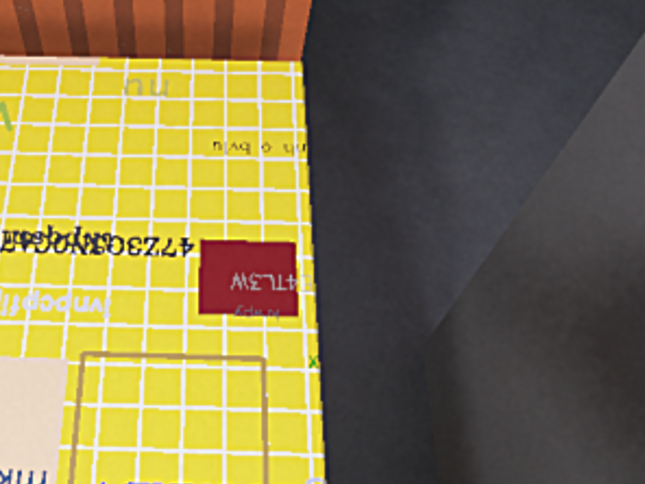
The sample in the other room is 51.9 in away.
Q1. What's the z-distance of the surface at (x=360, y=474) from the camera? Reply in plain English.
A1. Somewhere near 46.2 in.

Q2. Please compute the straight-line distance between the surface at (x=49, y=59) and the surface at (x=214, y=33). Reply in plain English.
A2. I get 5.8 in.

